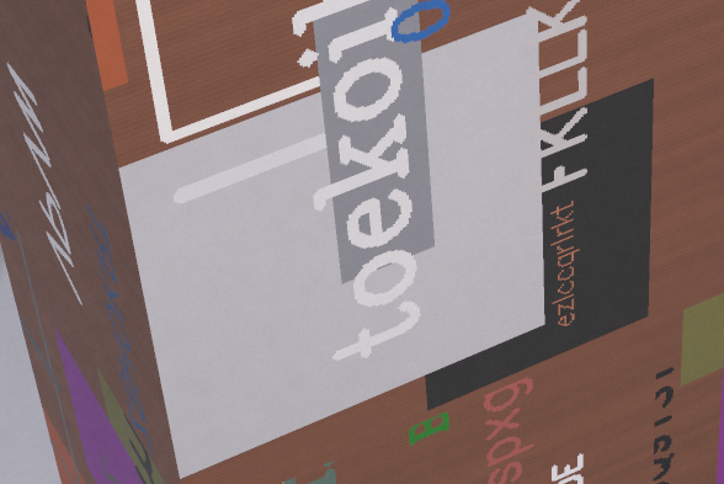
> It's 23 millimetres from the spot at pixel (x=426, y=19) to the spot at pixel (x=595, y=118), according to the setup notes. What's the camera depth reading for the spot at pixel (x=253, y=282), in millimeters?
201 millimetres
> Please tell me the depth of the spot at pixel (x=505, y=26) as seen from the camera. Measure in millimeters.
196 millimetres
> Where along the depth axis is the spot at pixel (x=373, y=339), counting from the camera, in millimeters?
213 millimetres
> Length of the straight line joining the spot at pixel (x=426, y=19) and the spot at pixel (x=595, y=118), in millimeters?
23 millimetres
